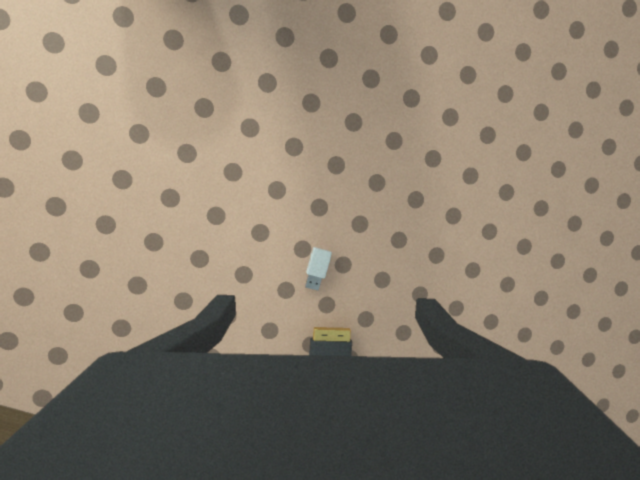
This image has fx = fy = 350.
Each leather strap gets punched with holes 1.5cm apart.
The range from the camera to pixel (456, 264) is 32.5cm.
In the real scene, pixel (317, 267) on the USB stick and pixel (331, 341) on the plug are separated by 6.6cm, point to point.
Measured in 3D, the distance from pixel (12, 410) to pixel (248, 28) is 152.7cm.
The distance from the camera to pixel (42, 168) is 27.3cm.
